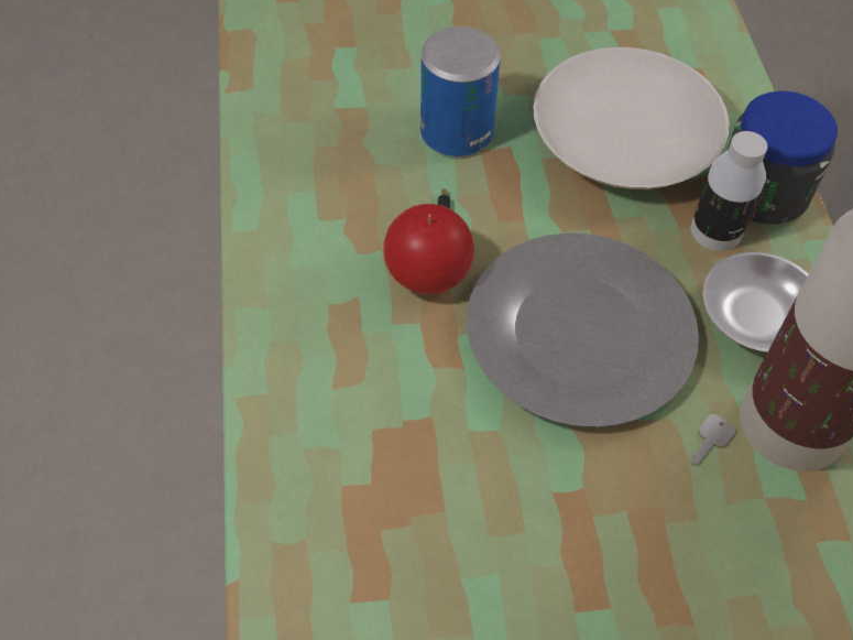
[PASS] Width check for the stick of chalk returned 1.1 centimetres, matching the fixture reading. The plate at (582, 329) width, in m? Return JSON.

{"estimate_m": 0.2}

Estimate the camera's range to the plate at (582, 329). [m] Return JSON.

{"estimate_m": 0.932}

